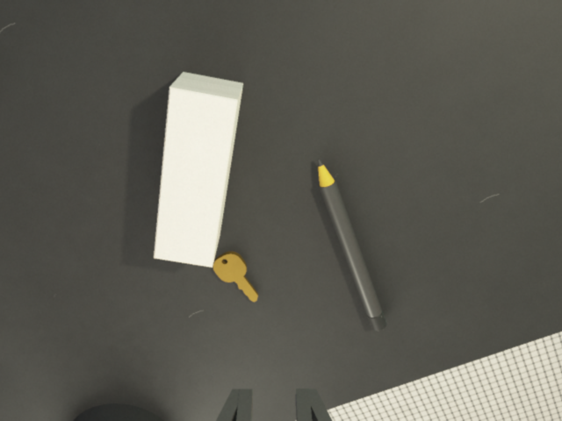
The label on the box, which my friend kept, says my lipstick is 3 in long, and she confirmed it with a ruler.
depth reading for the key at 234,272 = 13.7 in
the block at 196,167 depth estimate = 10.9 in
